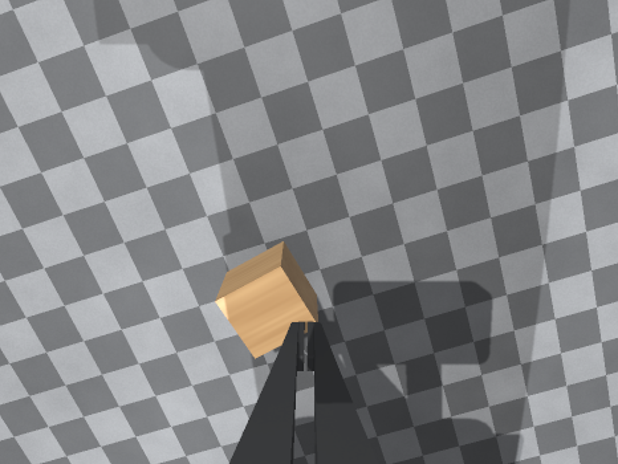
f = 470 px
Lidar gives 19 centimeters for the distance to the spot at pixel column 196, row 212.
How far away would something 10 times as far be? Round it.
190 centimeters
